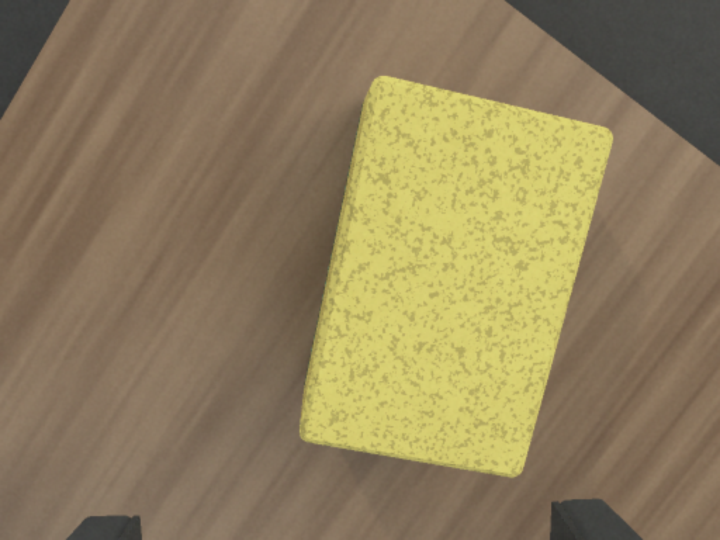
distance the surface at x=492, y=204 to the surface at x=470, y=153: 1.4 cm
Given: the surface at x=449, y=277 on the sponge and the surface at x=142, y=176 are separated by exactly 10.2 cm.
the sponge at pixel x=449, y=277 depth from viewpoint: 14.9 cm
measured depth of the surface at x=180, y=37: 17.2 cm
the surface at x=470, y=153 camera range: 14.4 cm
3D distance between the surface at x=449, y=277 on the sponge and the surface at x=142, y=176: 10.2 cm
